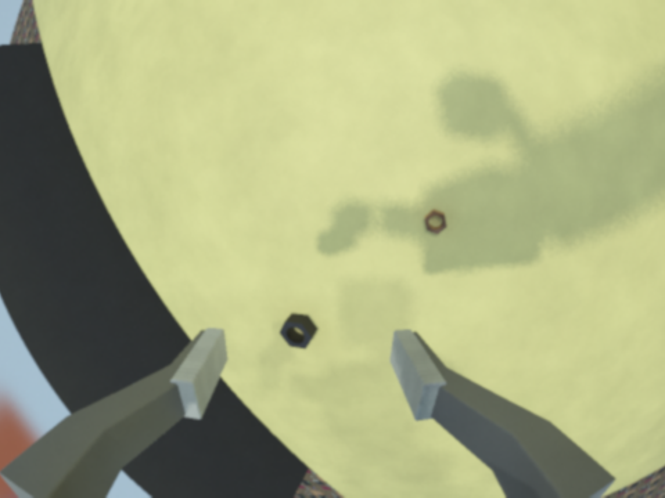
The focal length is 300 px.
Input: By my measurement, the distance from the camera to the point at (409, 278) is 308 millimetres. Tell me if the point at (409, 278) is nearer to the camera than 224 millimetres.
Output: no
